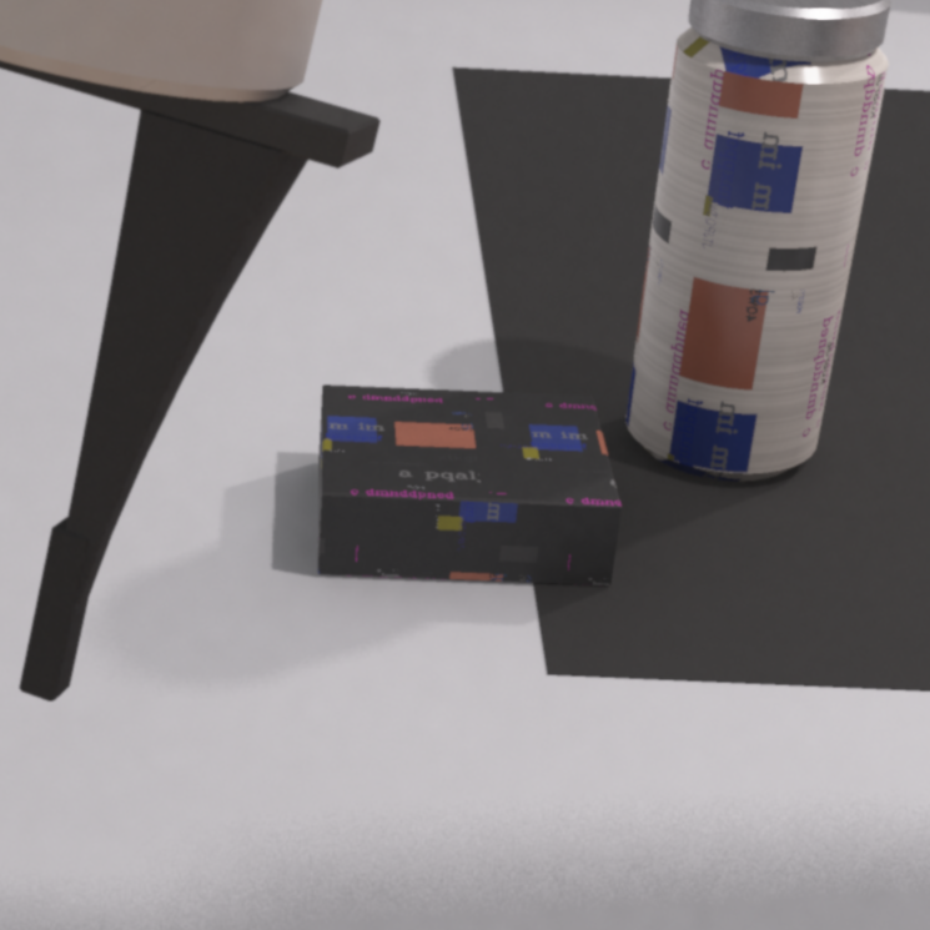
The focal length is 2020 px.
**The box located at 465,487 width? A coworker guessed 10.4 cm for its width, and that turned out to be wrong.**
8.5 cm

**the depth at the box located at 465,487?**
57.7 cm

